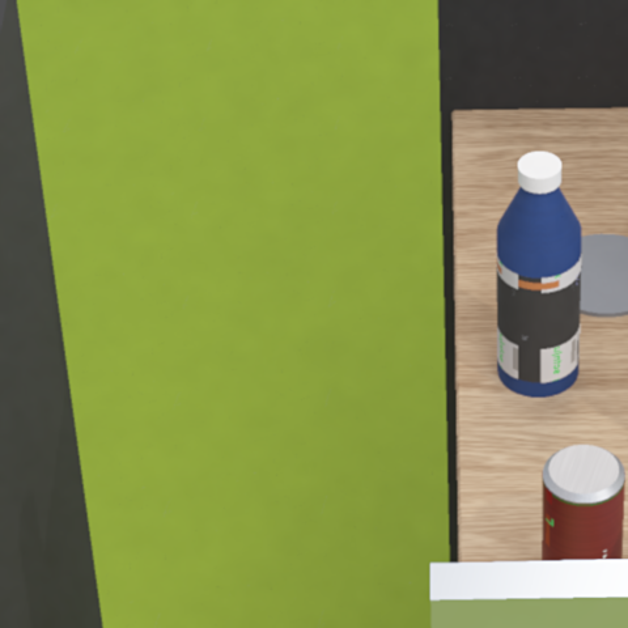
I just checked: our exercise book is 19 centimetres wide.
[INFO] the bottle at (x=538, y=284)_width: 6 centimetres
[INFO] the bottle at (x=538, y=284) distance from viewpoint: 203 centimetres
